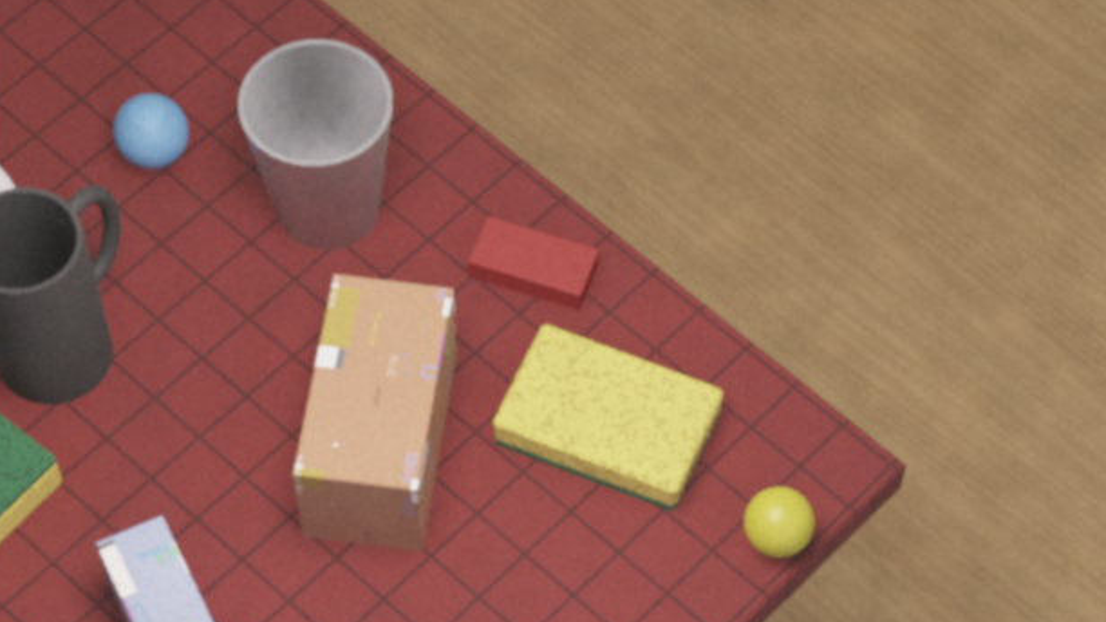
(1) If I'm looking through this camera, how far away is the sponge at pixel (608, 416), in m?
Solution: Around 1.47 metres
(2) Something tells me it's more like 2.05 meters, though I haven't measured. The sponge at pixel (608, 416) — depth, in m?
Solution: Around 1.47 metres
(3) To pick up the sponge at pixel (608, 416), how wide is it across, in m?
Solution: Around 0.08 metres
